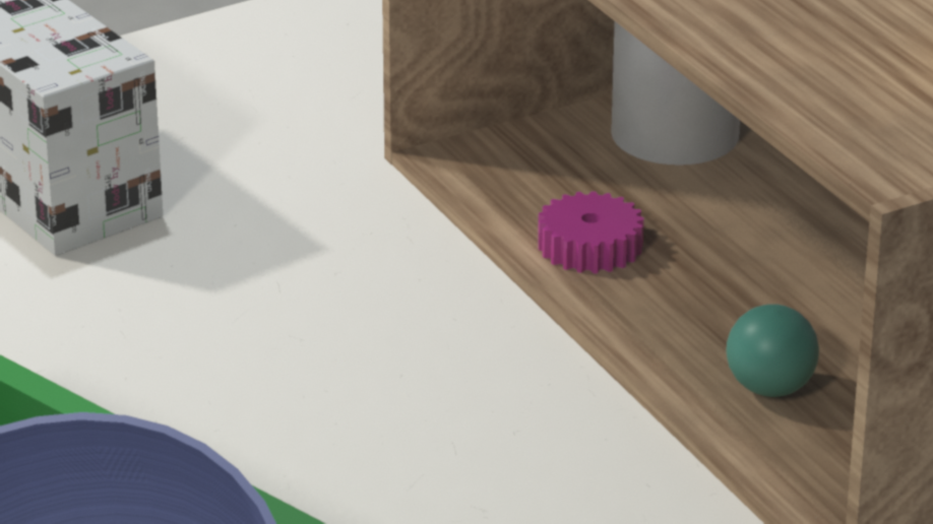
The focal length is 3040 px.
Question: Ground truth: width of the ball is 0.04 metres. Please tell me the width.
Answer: 0.04 metres.

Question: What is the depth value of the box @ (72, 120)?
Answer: ~1.43 metres.

